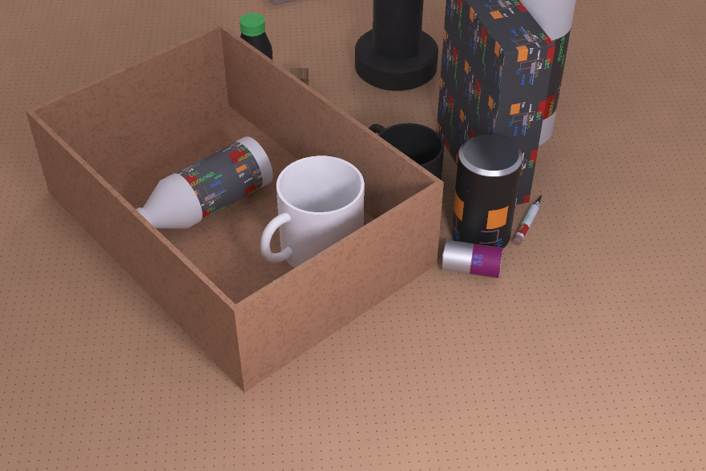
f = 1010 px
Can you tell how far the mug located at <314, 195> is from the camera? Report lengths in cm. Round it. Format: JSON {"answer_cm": 111}
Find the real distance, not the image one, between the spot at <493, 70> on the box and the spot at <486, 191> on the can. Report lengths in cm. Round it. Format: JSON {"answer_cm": 12}
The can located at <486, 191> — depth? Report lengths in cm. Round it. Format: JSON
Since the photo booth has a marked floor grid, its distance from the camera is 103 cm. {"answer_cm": 103}
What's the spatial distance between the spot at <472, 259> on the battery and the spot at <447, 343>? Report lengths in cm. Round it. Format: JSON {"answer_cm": 10}
